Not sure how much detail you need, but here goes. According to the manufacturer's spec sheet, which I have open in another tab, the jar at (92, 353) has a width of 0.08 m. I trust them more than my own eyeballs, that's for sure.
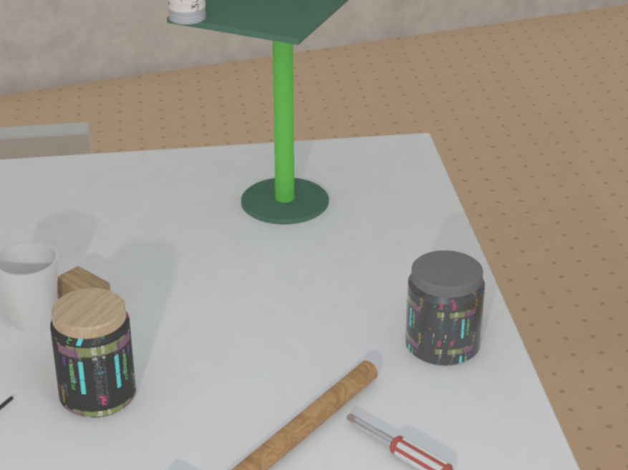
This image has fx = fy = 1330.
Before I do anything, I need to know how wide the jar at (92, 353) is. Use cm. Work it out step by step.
Actual size = 8.0 cm (given)
No estimate is needed, so the answer is 8.0 cm.
